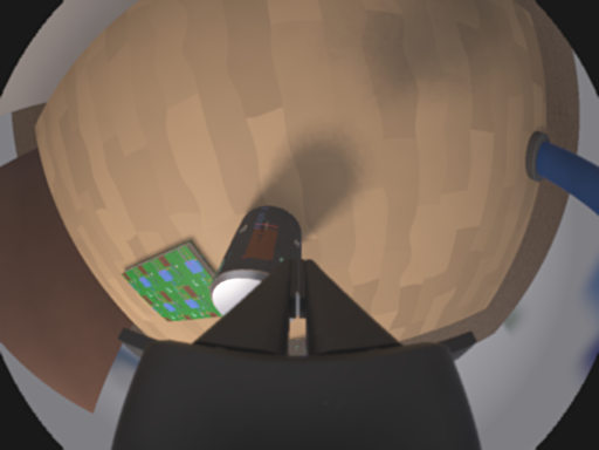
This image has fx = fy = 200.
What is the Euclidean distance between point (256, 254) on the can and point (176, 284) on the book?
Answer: 8.9 inches
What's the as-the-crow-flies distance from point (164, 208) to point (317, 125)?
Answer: 8.3 inches
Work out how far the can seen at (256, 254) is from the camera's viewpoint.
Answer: 5.6 inches
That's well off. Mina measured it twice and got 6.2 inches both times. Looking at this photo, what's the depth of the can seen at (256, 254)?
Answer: 6.2 inches
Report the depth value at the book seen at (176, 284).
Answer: 11.9 inches
